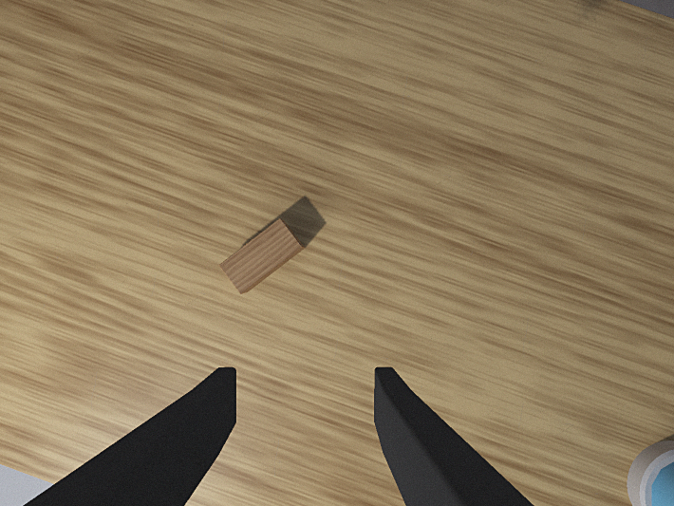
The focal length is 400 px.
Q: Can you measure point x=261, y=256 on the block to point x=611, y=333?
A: The straight-line distance between point x=261, y=256 on the block and point x=611, y=333 is 0.368 m.
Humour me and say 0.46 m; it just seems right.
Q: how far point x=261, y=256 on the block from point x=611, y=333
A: Straight-line distance, point x=261, y=256 on the block to point x=611, y=333: 0.368 m.
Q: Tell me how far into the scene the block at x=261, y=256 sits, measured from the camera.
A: The distance between the lens and the block at x=261, y=256 is 0.386 m.
